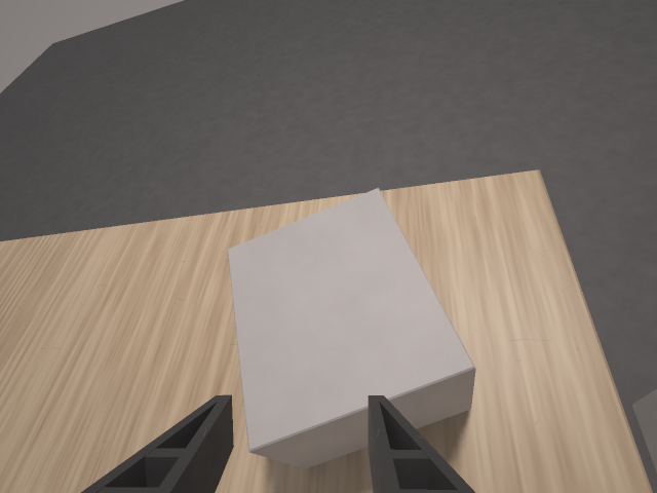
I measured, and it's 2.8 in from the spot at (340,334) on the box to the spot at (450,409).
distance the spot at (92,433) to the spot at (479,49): 77.2 in
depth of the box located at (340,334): 6.4 in
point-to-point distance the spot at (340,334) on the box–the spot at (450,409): 2.8 in
